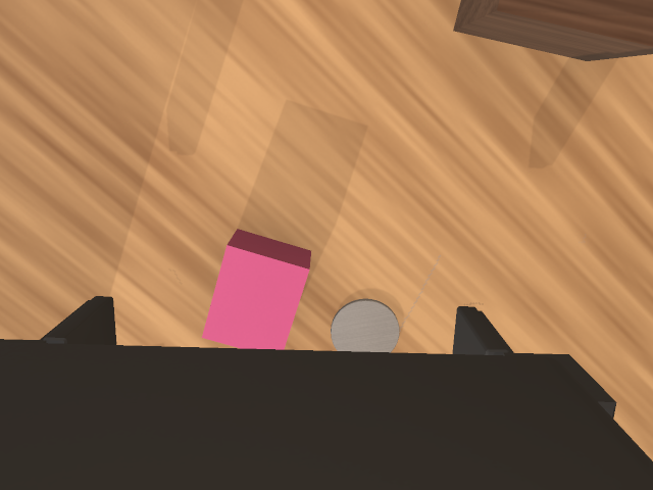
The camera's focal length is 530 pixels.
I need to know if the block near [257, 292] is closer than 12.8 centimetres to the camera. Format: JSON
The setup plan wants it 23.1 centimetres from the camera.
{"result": false}
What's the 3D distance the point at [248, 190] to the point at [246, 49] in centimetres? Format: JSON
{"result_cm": 4.5}
